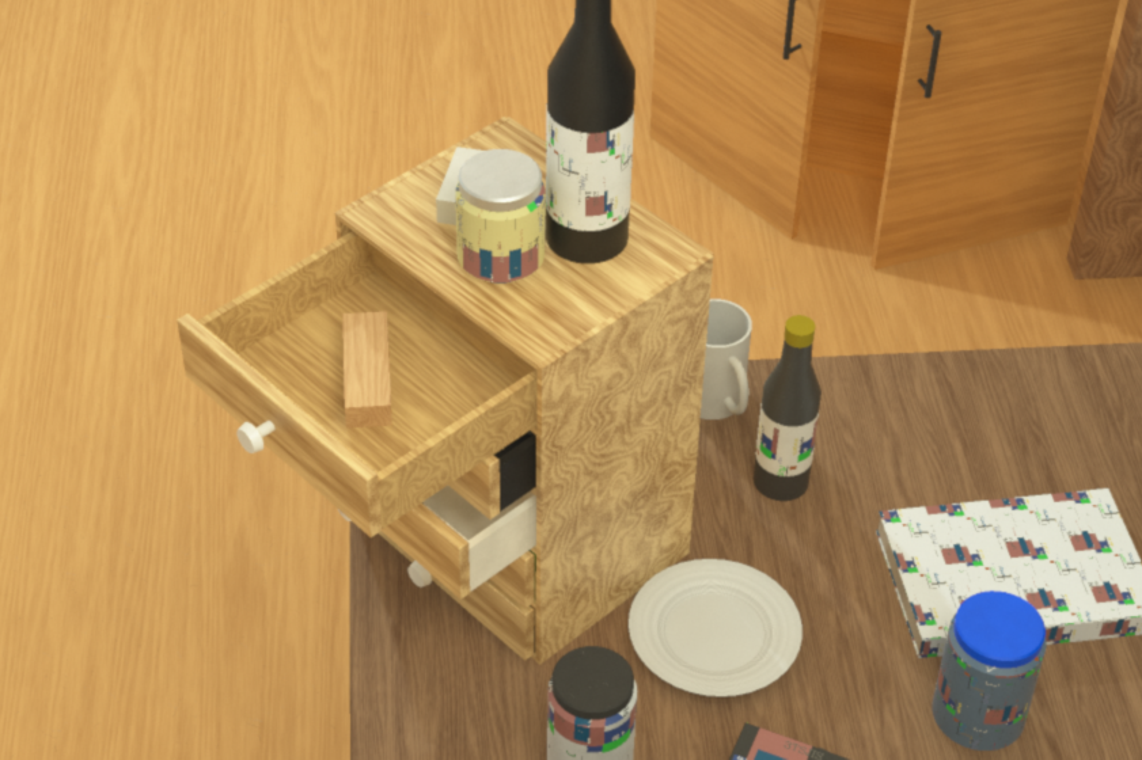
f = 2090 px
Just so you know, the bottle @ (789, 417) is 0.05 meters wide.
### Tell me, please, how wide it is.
0.05 meters.

